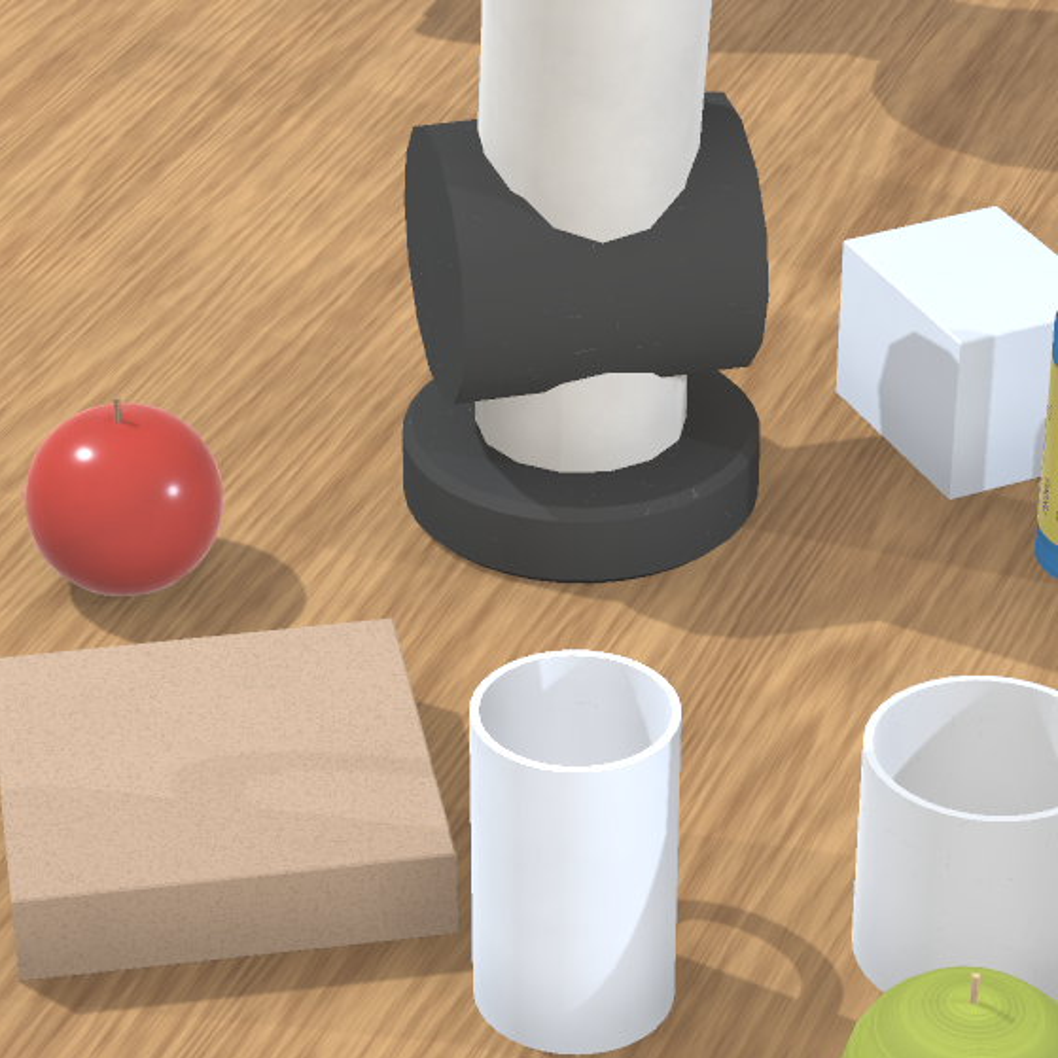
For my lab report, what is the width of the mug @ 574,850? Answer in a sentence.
I'd say 6.6 cm.
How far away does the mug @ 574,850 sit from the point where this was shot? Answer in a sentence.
It's roughly 116.3 cm from the lens.
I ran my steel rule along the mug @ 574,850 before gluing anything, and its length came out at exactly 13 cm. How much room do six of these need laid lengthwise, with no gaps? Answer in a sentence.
That would be 78 cm.
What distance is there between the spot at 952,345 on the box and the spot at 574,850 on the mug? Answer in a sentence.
It comes to 37.2 cm.
